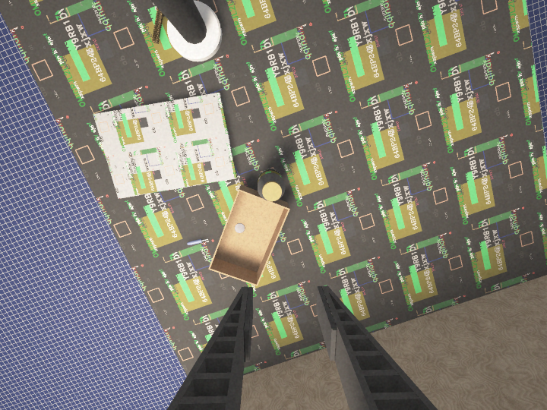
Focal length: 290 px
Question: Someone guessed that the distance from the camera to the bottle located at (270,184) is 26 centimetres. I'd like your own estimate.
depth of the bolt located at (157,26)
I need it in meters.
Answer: Approximately 0.494 m

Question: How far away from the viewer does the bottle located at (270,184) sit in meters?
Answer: Approximately 0.447 m

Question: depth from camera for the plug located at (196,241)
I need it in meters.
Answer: Approximately 0.589 m

